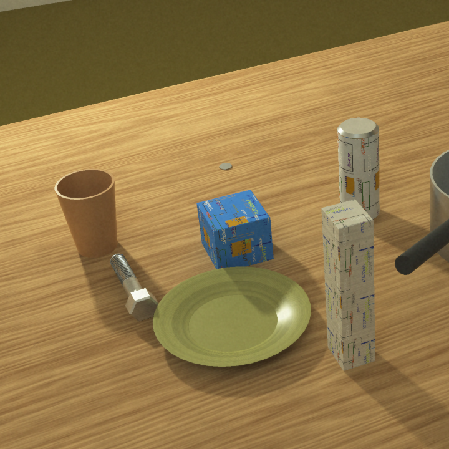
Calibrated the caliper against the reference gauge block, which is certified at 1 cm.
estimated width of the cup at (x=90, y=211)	6.4 cm
